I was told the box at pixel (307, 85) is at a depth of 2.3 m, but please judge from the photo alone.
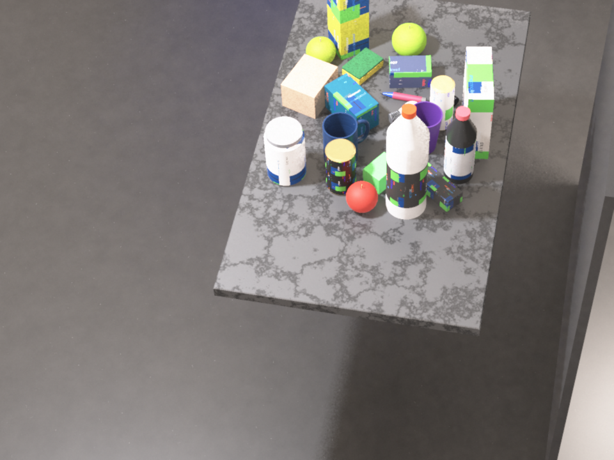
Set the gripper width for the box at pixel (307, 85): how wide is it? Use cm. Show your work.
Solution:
Distance from the camera ~ 319.6 cm
Endpoints: (287, 75), (324, 92)
Apparent span = sqrt((324 - 287)**2 + (92 - 75)**2) = 41 px
Focal length ~ 1400 px
Real span = distance from the camera * apparent span / focal length = 319.6 * 41 / 1400 = 9.4 cm
